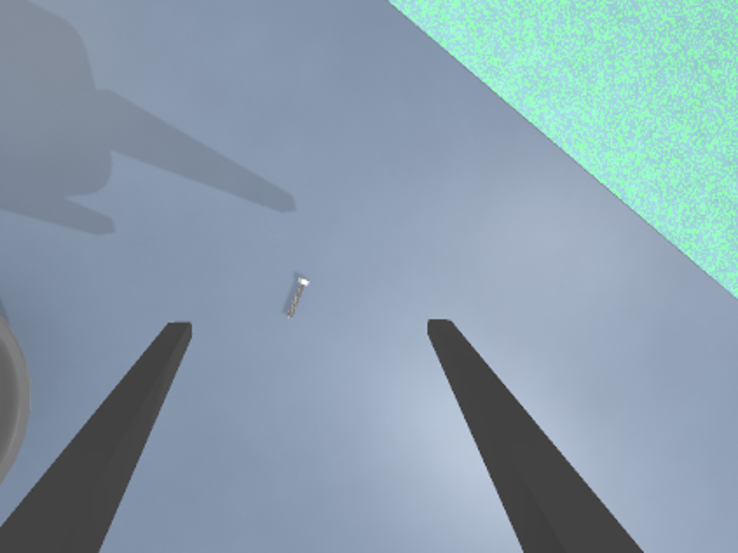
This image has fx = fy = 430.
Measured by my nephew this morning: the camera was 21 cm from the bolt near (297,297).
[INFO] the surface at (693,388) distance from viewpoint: 29.3 cm.
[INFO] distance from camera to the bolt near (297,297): 21 cm.
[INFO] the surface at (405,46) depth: 21.2 cm.
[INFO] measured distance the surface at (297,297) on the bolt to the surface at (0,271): 13.1 cm.
